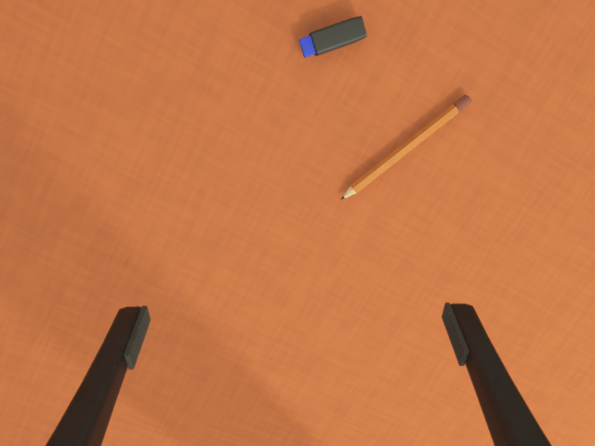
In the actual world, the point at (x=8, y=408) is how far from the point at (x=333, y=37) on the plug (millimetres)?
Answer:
361
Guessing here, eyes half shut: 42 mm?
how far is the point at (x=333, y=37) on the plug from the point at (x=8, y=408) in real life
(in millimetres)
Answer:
361
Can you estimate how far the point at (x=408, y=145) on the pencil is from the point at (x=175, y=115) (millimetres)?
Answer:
160
